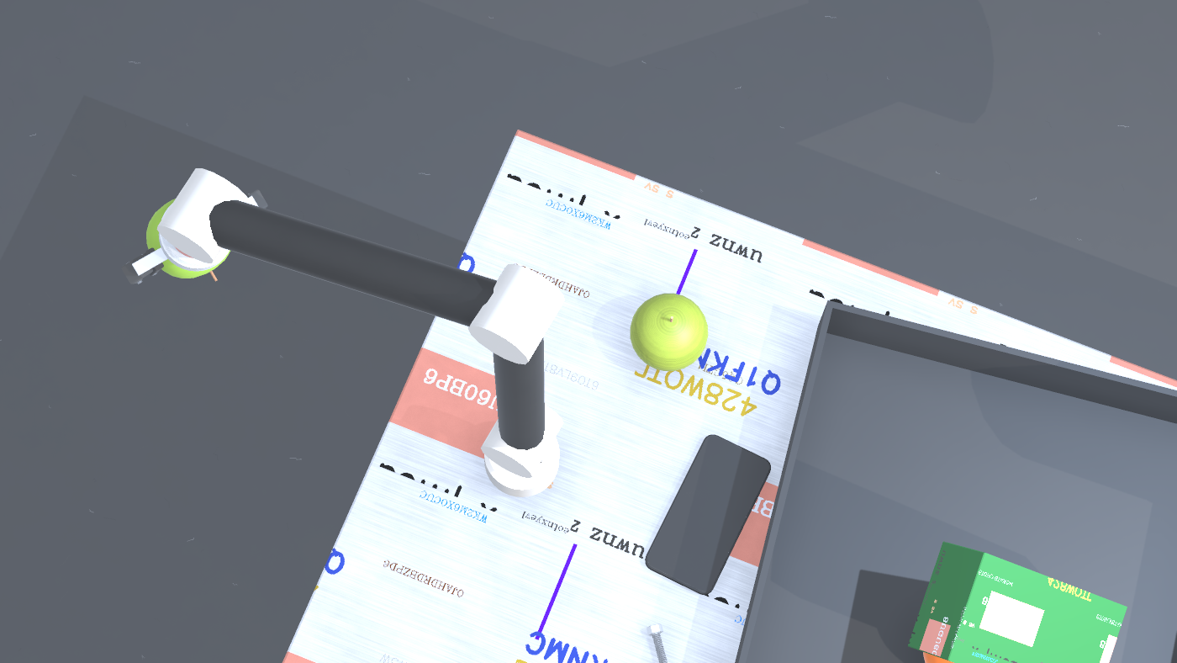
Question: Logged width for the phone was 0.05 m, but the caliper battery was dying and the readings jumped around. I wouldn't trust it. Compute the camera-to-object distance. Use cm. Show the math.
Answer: Actual size ≈ 6.7 cm
Opposite edges: (675, 498), (741, 530)
Apparent size = √((741 - 675)² + (530 - 498)²) = 73 px
Focal length ≈ 2440 px
Distance = focal length · actual size / apparent size = 2440 · 6.7 / 73 = 223.9 cm
